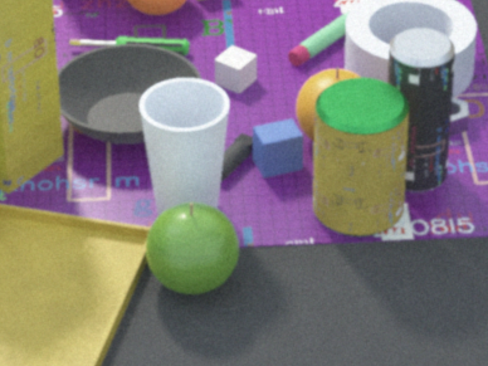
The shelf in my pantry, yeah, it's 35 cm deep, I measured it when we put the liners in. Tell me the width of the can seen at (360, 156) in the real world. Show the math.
Depth ≈ 157.5 cm
Edges: (315, 156), (405, 158)
Apparent size = √((405 - 315)² + (158 - 156)²) = 90 px
Focal length ≈ 2000 px
Physical size = depth · apparent size / focal length = 157.5 · 90 / 2000 = 7.1 cm
